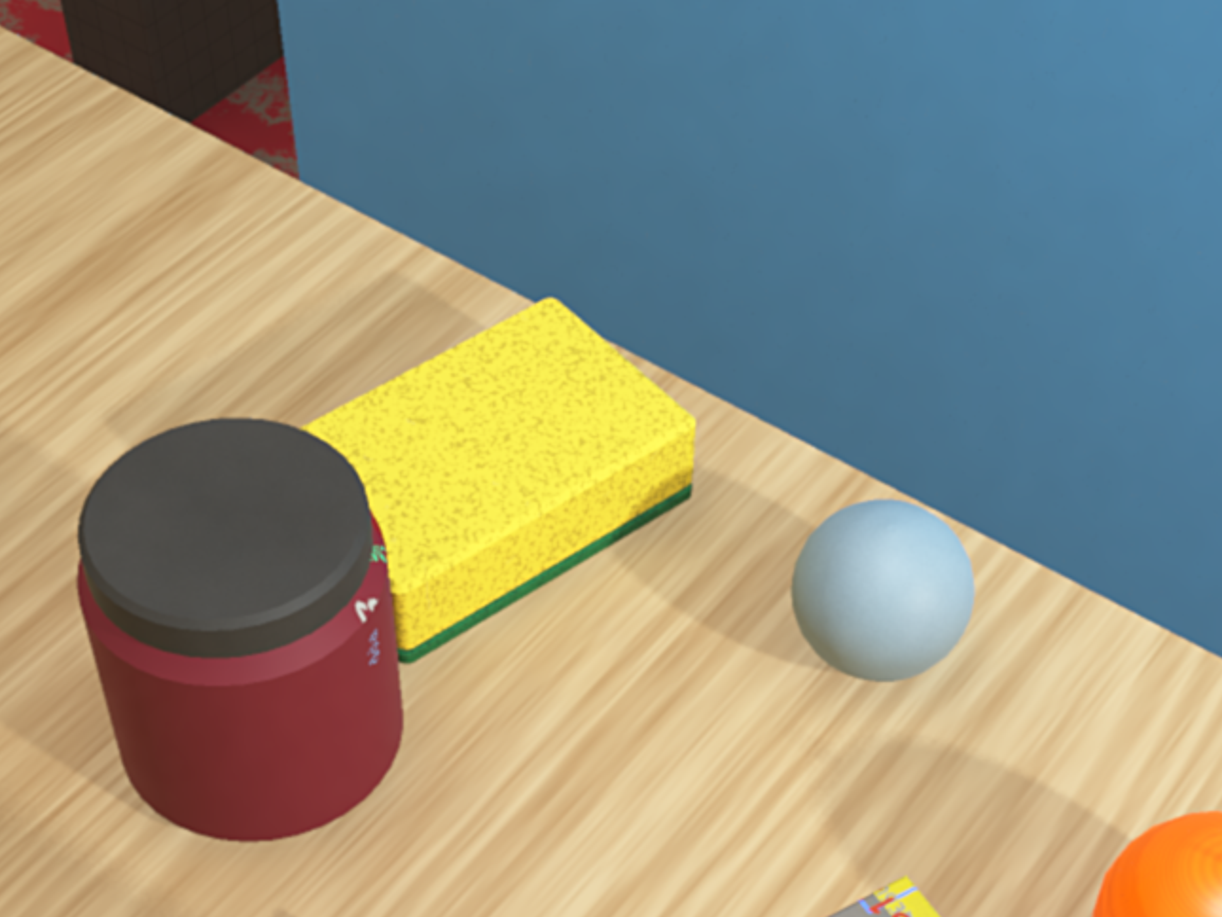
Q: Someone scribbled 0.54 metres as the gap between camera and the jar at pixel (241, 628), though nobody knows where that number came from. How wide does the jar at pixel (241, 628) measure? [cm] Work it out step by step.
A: Depth ~ 59.2 cm
Opposite edges: (94, 659), (392, 599)
Size in the image = sqrt((392 - 94)**2 + (659 - 599)**2) = 304 px
Focal length ~ 2270 px
Physical size = depth * size in the image / focal length = 59.2 * 304 / 2270 = 7.9 cm
